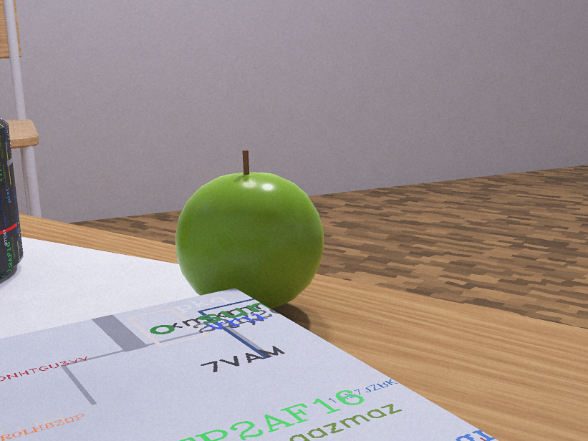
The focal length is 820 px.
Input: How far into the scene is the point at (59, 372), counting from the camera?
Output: roughly 246 mm
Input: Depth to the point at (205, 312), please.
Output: roughly 292 mm
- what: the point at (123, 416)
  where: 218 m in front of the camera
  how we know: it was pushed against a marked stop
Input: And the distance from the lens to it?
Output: That 218 m doesn't fit this picture. I'd estimate 218 mm.
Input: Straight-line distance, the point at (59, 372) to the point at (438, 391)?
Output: roughly 125 mm
